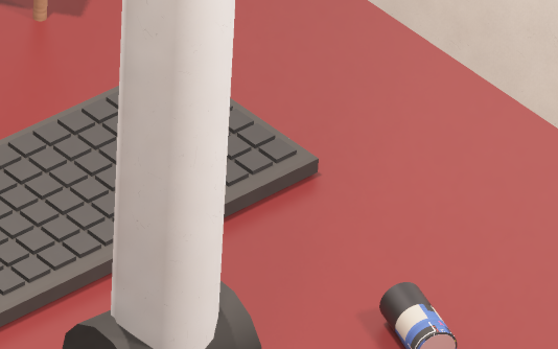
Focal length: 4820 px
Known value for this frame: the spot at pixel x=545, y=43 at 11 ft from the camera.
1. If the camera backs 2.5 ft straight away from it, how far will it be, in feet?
13.5
